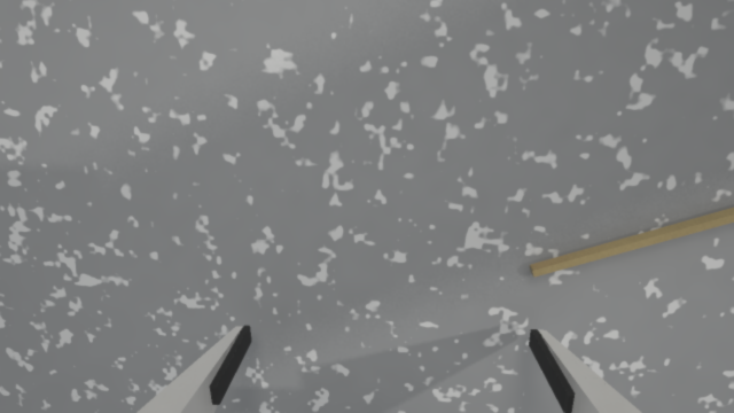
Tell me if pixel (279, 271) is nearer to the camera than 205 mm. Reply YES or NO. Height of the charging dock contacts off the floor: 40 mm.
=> YES
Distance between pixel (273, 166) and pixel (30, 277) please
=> Around 97 mm.
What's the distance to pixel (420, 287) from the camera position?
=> Somewhere near 132 mm.
